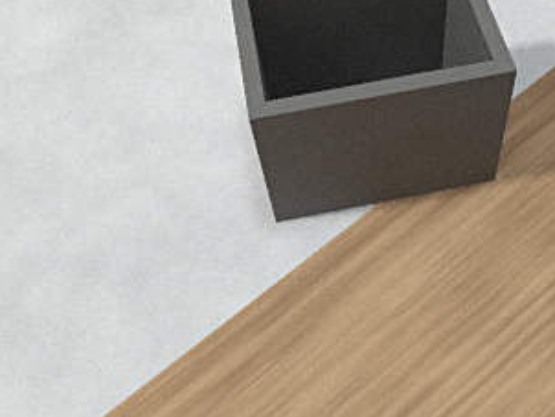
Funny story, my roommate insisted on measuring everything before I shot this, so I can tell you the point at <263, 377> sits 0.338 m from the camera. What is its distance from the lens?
0.338 m
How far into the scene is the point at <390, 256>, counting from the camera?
0.36 m
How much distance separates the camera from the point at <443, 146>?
0.342 m
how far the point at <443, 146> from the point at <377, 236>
0.057 m
